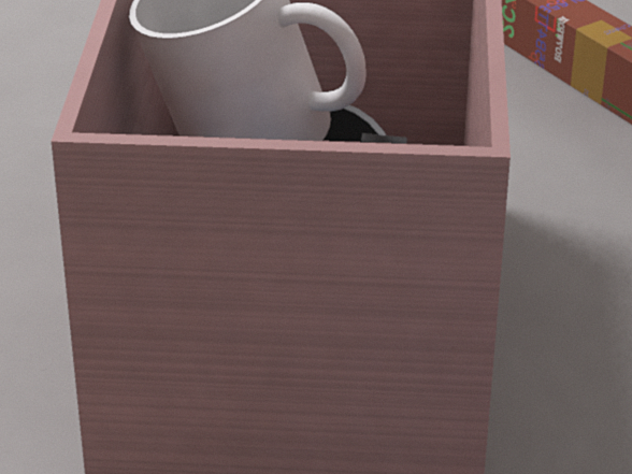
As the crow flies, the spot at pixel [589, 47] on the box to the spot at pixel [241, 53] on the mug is 41.5 centimeters.
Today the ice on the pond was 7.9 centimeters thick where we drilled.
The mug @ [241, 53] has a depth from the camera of 85 centimeters.
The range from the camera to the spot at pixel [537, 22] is 123.4 centimeters.
